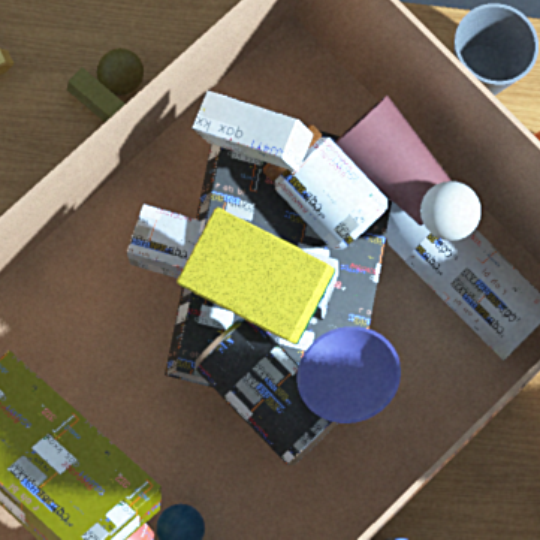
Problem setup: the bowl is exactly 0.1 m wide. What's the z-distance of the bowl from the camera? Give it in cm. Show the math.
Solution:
Real size ~ 10.0 cm (from the question)
Opposite edges: (302, 398), (394, 351)
Size in the image = sqrt((394 - 302)**2 + (398 - 351)**2) = 103 px
Focal length ~ 3110 px
Depth = focal length * real size / size in the image = 3110 * 10.0 / 103 = 301.9 cm
